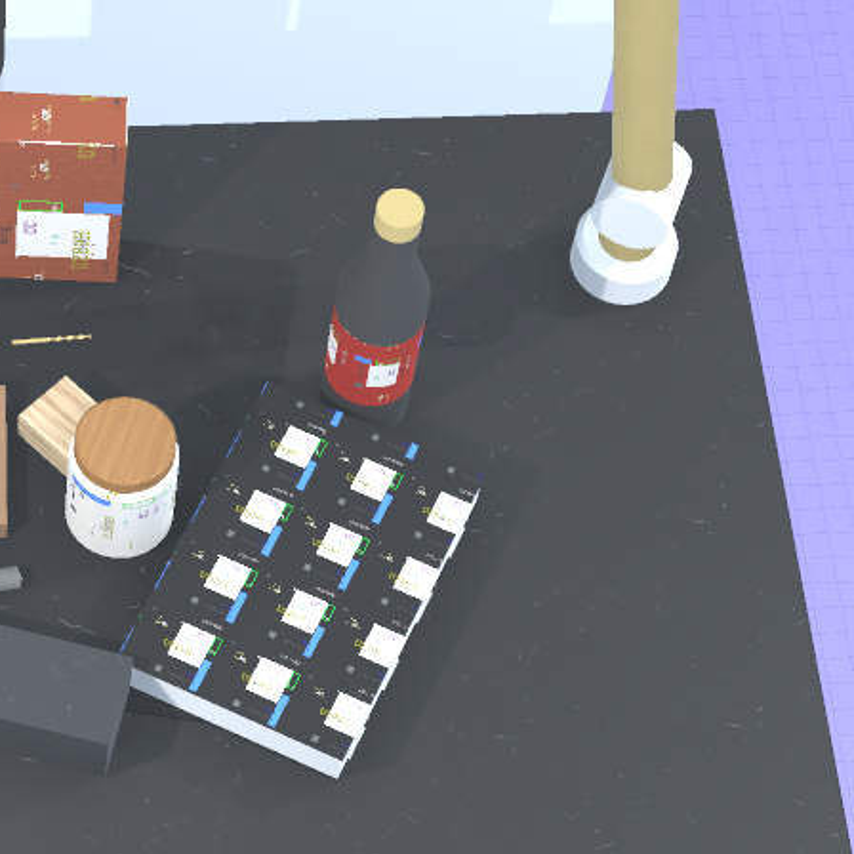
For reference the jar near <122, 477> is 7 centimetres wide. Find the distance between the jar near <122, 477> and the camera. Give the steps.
True span = 7.0 cm (your figure)
Edges: (67, 473), (176, 481)
Span in the image = √((176 - 67)² + (481 - 473)²) = 109 px
Focal length ≈ 3700 px
Depth = focal length × true span / span in the image = 3700 × 7.0 / 109 = 237.6 cm
